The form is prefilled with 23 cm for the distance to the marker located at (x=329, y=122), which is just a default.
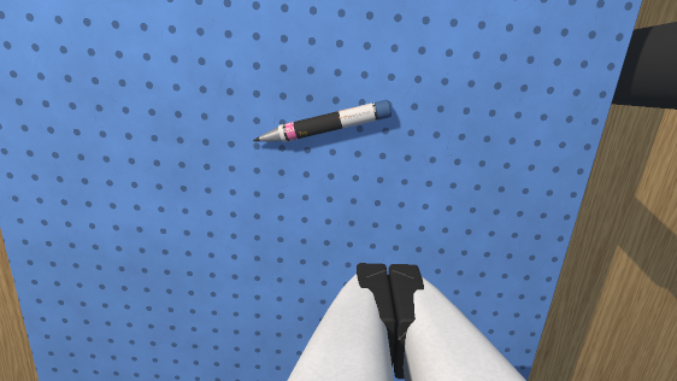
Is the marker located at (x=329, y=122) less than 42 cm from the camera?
Yes
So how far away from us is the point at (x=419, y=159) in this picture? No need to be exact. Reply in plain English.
The point at (x=419, y=159) sits about 31 cm away.
